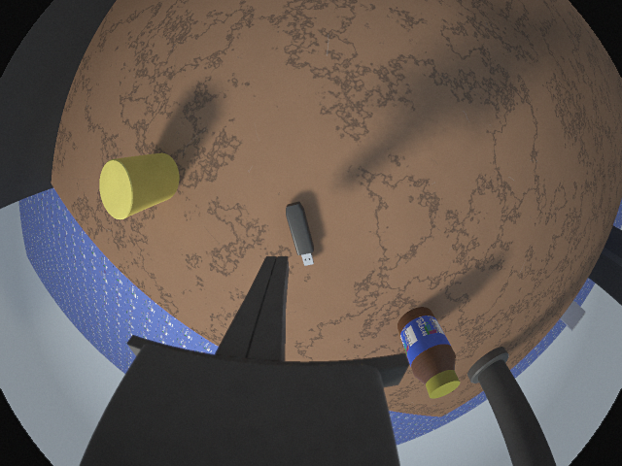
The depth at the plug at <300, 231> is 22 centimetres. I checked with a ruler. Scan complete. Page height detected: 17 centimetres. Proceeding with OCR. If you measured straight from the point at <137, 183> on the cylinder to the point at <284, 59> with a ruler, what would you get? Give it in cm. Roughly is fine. about 19 centimetres
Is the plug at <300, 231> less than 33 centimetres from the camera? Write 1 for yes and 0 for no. 1
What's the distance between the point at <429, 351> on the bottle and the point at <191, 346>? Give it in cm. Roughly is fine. about 265 centimetres
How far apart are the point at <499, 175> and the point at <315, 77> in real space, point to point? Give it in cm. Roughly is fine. about 25 centimetres
